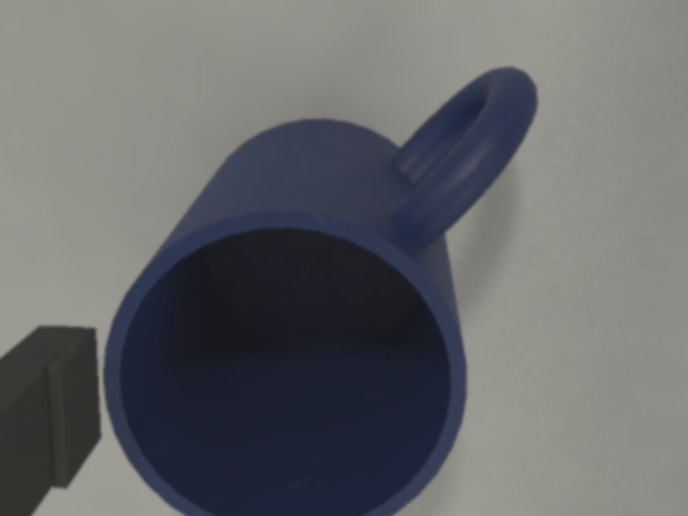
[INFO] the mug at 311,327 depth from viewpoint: 27.1 centimeters.
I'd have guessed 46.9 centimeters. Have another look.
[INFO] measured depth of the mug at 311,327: 27.1 centimeters.
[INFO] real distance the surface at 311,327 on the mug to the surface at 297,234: 2.6 centimeters.
